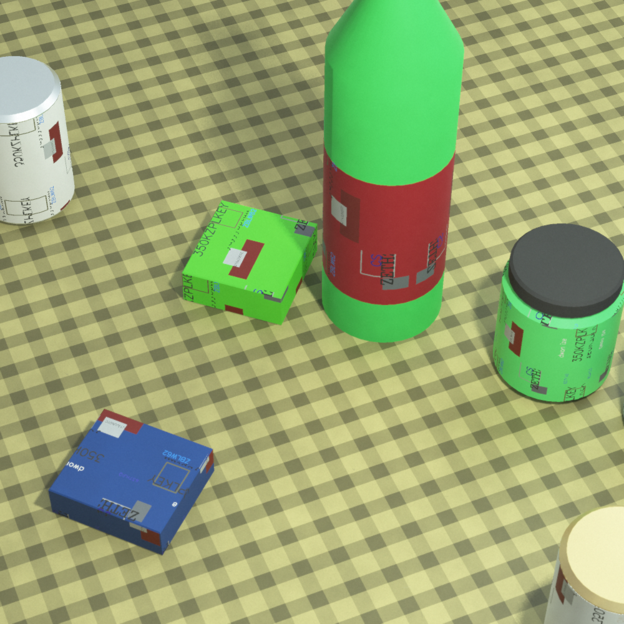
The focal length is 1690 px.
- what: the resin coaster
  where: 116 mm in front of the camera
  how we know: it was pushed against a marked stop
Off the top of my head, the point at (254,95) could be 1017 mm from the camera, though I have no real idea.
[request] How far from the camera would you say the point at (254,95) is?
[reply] About 1392 mm.
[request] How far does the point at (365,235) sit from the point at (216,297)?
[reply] About 143 mm.
